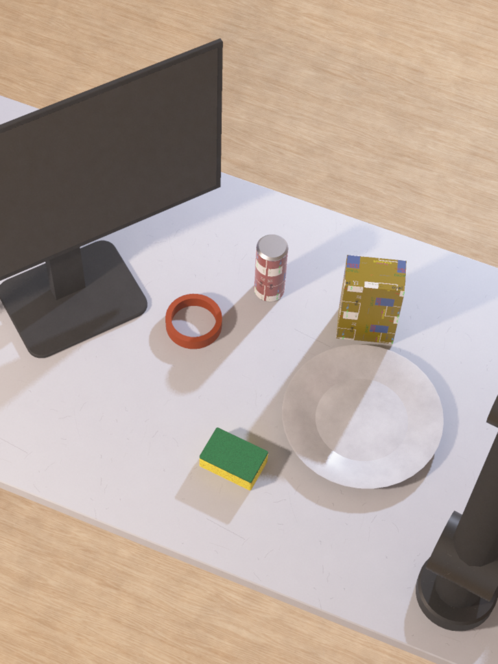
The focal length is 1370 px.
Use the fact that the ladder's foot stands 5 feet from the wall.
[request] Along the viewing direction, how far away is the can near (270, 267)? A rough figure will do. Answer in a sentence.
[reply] Along the camera's viewing axis, the can near (270, 267) is 7 feet out.
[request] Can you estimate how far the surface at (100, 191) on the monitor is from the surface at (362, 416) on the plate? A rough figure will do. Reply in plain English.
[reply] Straight-line distance, the surface at (362, 416) on the plate to the surface at (100, 191) on the monitor: 2 feet.
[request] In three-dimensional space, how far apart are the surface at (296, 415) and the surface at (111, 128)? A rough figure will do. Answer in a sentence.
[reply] The 3D distance between the surface at (296, 415) and the surface at (111, 128) comes to 2 feet.
